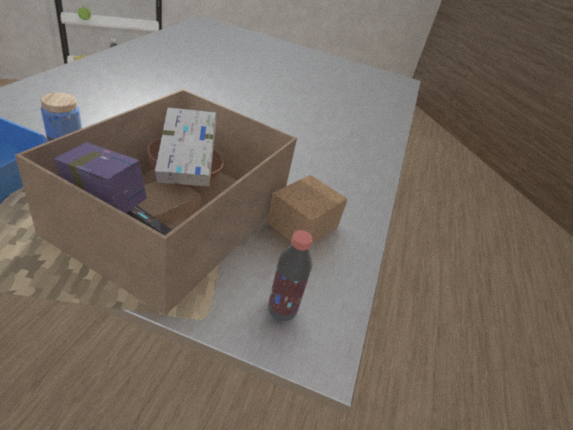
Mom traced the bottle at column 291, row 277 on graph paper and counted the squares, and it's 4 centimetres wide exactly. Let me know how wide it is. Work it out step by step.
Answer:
True span = 4.0 cm, as given
There's nothing to calculate: the width is 4.0 cm.
